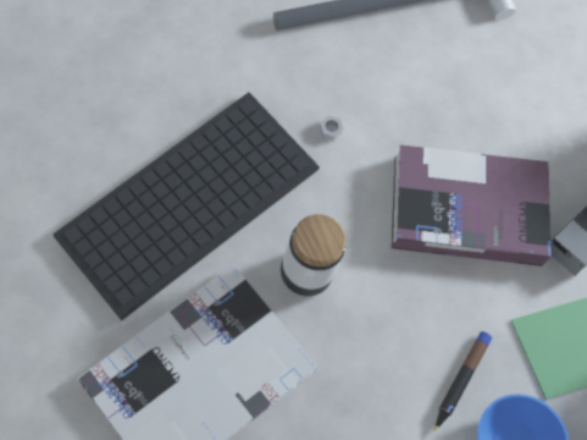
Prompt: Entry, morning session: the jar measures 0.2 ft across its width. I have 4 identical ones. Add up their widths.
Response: 0.8 ft

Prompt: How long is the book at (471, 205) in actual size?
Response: 0.6 ft

